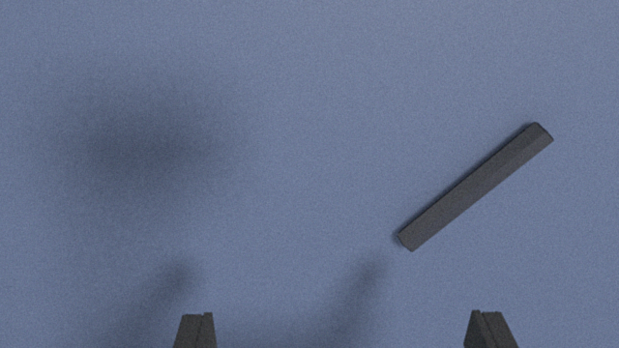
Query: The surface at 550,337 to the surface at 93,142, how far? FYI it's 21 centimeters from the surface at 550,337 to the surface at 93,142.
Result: 21 centimeters
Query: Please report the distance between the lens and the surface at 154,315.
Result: about 19 centimeters
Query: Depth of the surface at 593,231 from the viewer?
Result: about 18 centimeters
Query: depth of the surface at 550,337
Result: about 21 centimeters
